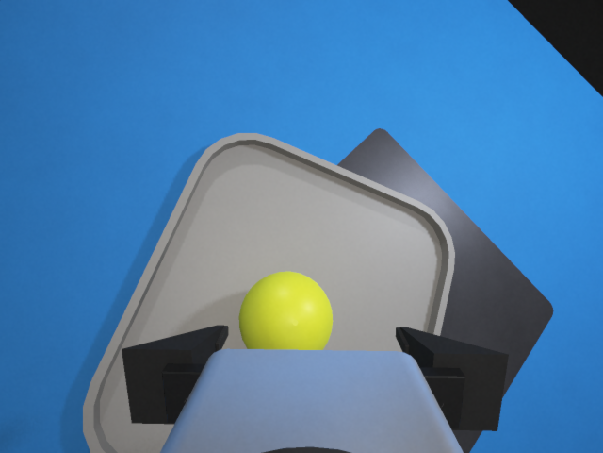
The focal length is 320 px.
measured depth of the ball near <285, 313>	8.3 inches.
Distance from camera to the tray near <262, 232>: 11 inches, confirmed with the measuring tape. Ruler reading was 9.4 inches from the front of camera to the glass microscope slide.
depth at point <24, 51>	10.6 inches.
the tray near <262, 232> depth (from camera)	11 inches.
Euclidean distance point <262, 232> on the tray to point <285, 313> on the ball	3.7 inches.
